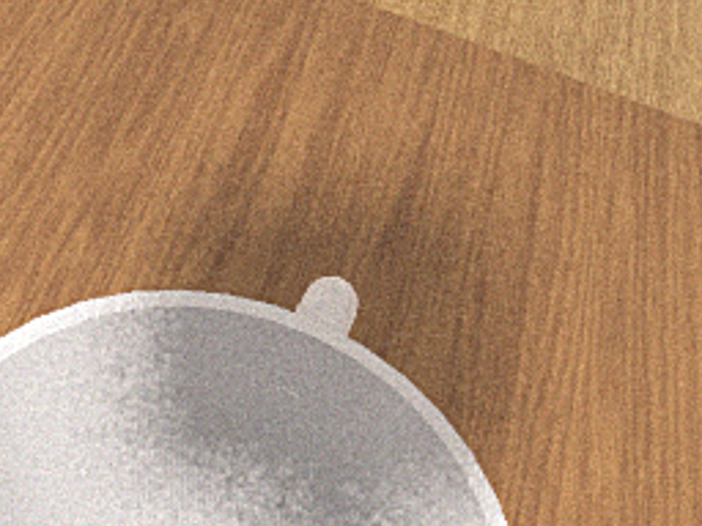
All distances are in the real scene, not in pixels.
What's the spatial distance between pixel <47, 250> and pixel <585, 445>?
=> The distance from pixel <47, 250> to pixel <585, 445> is 14.1 centimetres.
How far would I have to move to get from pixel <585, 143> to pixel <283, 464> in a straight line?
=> From pixel <585, 143> to pixel <283, 464> it is 21.1 centimetres.
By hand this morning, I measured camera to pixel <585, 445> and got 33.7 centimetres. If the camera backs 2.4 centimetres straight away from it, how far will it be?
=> It works out to 36.1 centimetres.
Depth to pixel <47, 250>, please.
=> Relative to the camera, pixel <47, 250> sits at a depth of 32.7 centimetres.
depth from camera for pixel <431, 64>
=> Seen from the camera, pixel <431, 64> lies at a depth of 41.6 centimetres.
